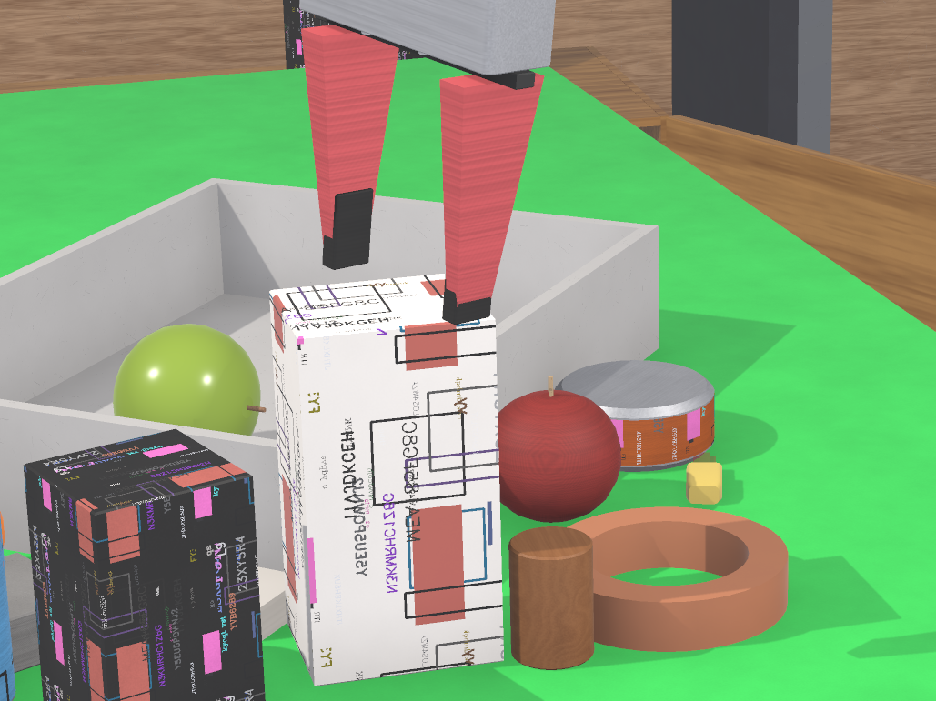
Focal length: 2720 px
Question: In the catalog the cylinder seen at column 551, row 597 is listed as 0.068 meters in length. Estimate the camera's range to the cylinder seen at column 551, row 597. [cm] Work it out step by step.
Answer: Real span ≈ 6.8 cm (as stated)
Edges: (550, 526), (552, 669)
Span in pixels = √((552 - 550)² + (669 - 526)²) = 143 px
Depth = focal length · real span / span in pixels = 2720 · 6.8 / 143 = 129.3 cm
